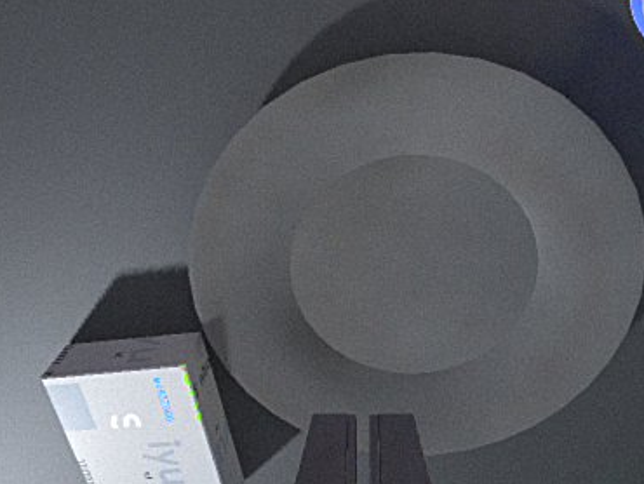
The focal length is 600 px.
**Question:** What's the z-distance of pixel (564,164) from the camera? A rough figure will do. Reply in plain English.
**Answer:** Estimated at 23 centimeters.

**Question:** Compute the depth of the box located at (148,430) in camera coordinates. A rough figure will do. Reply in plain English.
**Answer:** 29 centimeters.

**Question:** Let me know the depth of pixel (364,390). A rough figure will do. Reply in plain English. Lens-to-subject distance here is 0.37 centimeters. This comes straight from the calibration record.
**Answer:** I think there's been a mix-up: it looks like 29 centimeters, not 0.37 centimeters.

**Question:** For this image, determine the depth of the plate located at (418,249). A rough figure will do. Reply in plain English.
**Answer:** It's about 26 centimeters away.

